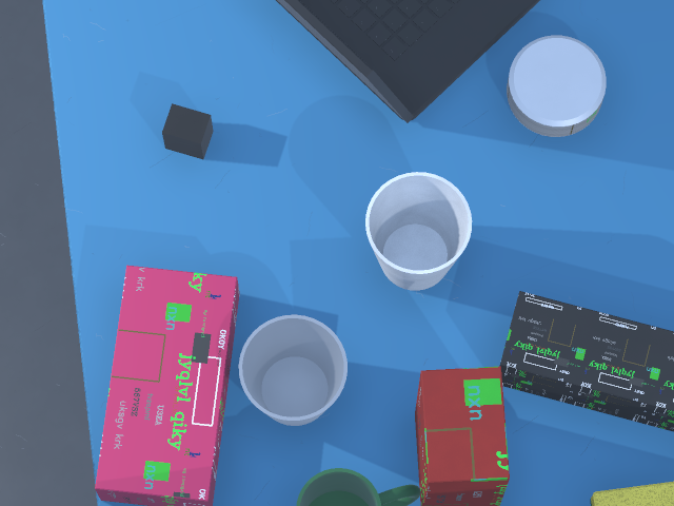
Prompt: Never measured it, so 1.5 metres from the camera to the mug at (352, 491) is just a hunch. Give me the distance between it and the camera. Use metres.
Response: 1.98 metres

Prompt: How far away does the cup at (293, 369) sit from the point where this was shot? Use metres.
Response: 2.01 metres

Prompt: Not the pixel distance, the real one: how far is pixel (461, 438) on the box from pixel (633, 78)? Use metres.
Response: 0.42 metres

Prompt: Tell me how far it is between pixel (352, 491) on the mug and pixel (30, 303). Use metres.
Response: 1 metre

